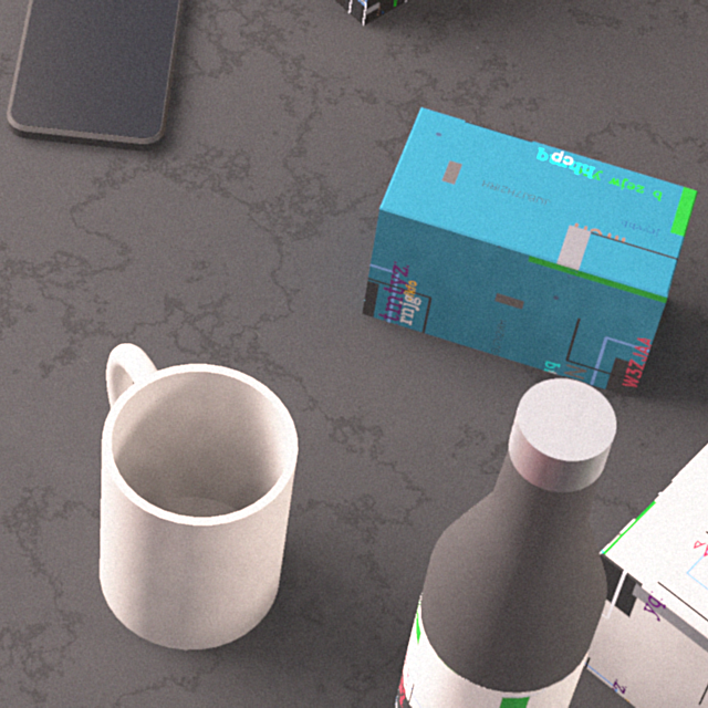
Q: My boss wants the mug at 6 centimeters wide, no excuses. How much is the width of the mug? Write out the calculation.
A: Depth: about 82.2 cm
Edge pixels: (102, 493), (289, 505)
Size in the image = sqrt((289 - 102)^2 + (505 - 493)^2) = 187 px
Focal length: about 2250 px
Real size = depth * size in the image / focal length = 82.2 * 187 / 2250 = 6.8 cm
